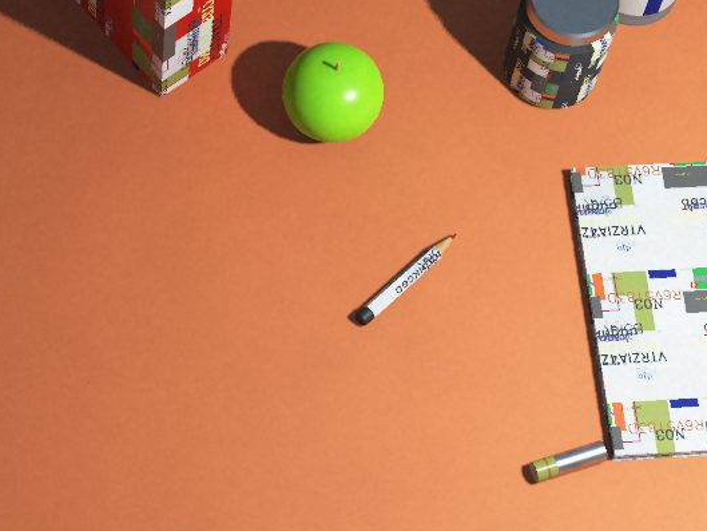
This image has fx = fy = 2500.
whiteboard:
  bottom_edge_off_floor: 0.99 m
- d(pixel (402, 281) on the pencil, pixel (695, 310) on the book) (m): 0.2
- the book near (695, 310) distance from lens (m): 1.72
